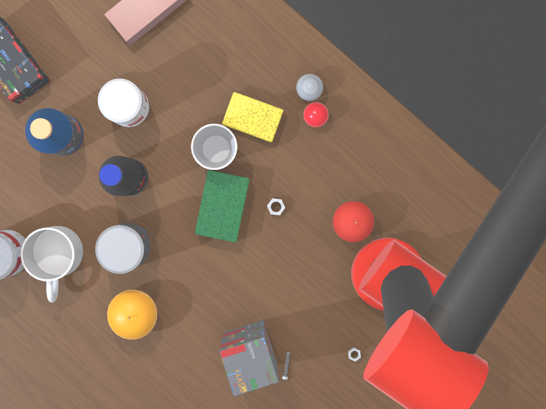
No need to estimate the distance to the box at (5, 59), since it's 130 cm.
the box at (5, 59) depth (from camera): 130 cm.
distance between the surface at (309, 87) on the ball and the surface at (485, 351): 41.9 cm.
